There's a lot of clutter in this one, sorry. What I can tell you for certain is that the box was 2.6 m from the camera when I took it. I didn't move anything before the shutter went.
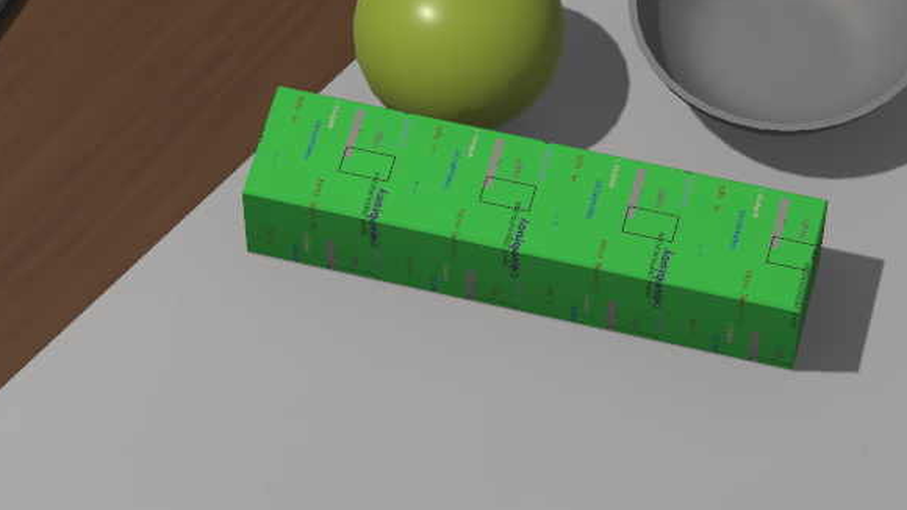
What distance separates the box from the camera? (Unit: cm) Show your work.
Depth = 260.0 cm (given)
No estimate is needed, so the answer is 260.0 cm.
